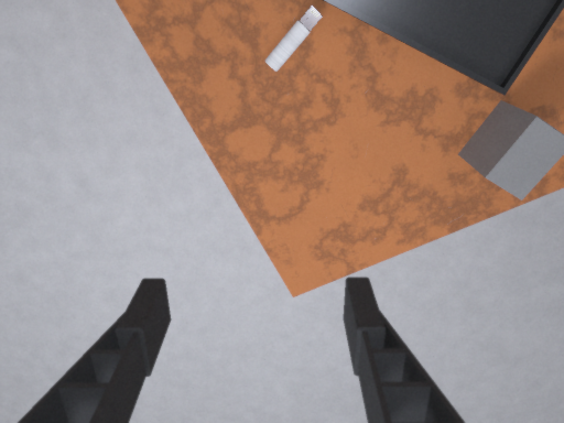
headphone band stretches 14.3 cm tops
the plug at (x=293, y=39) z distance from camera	34.8 cm
